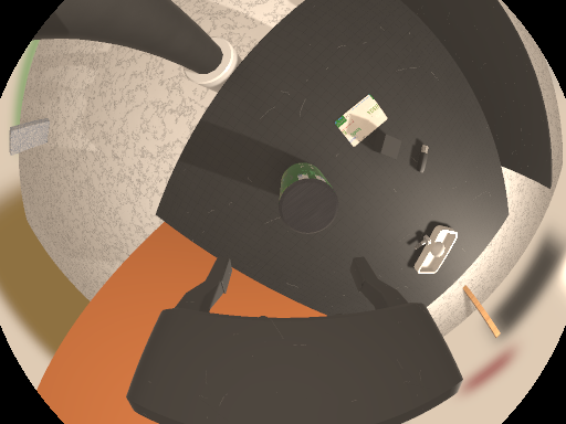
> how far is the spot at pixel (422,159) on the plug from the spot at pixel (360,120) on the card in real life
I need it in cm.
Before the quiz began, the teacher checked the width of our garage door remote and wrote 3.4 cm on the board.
The distance is about 14.4 cm.
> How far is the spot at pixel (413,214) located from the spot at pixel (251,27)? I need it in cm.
Roughly 116.7 cm.
